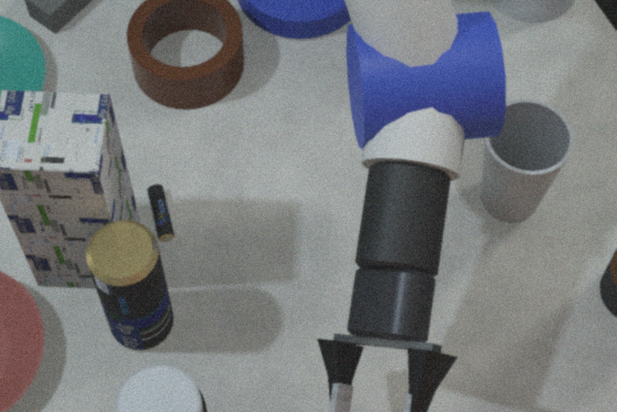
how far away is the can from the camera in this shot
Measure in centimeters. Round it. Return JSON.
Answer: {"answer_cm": 87}
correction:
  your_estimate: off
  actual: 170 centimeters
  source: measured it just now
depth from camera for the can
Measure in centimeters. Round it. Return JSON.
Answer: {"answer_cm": 170}
